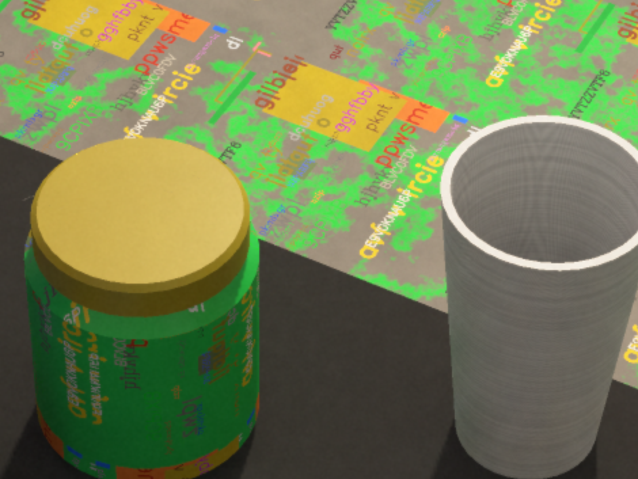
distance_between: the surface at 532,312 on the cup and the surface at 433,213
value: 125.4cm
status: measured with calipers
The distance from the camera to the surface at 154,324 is 88.5cm.
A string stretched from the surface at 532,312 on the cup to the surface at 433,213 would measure 125.4cm.
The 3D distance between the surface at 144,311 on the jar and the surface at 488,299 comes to 10.6cm.
